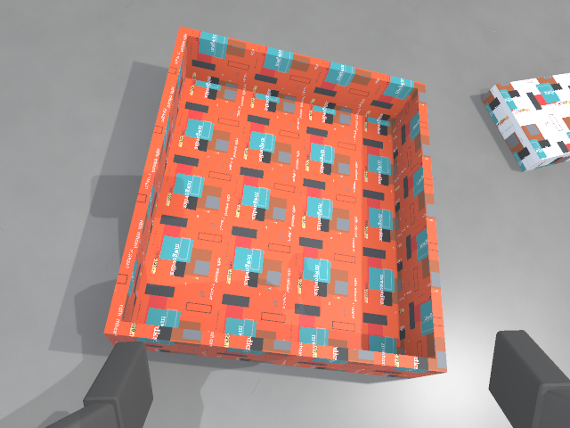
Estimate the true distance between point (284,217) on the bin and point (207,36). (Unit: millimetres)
I get 164 mm.
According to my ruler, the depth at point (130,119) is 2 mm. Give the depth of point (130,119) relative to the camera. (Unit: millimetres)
Roughly 387 mm. The 2 mm figure must have the wrong number or unit.
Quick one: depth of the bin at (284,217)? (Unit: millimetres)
That's 379 mm.
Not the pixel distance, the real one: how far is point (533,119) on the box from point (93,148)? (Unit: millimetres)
They're about 430 mm apart.
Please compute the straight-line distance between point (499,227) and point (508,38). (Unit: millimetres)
The distance is about 271 mm.
